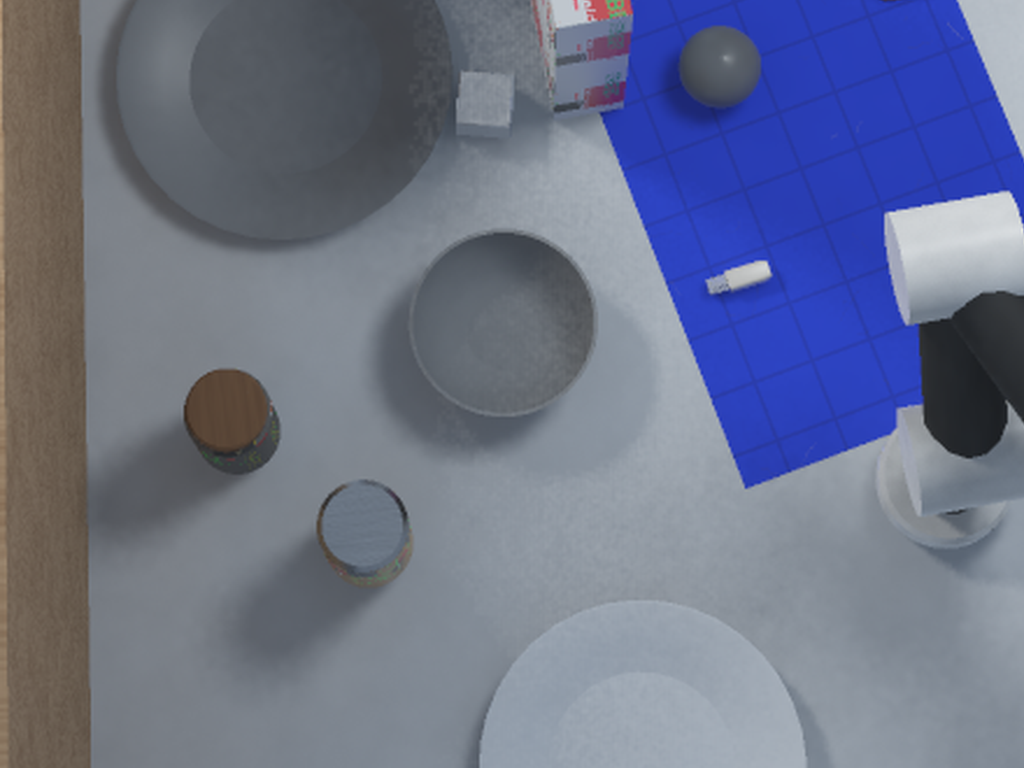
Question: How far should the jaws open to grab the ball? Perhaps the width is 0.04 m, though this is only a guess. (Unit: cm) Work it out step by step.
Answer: Distance from the camera ~ 288.1 cm
Endpoints: (680, 66), (759, 66)
Apparent size = 759 - 680 = 79 px
Focal length ~ 3810 px
Real size = distance from the camera * apparent size / focal length = 288.1 * 79 / 3810 = 6.0 cm
